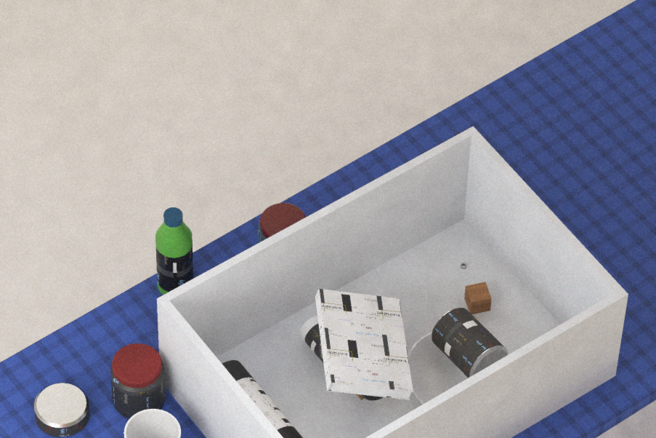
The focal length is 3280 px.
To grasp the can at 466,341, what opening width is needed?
~0.07 m.

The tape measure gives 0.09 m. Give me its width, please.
0.09 m.

